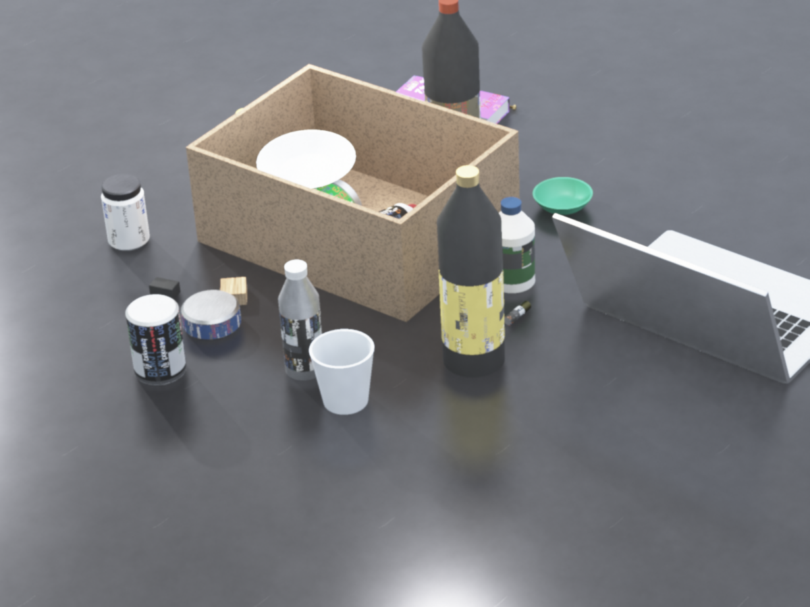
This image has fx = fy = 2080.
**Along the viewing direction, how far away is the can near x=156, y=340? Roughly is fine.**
roughly 287 cm

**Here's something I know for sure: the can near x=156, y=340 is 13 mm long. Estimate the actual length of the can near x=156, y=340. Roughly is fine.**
It looks closer to 13 cm, so I'd double-check that 13 mm.

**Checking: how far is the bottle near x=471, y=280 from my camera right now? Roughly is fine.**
roughly 281 cm

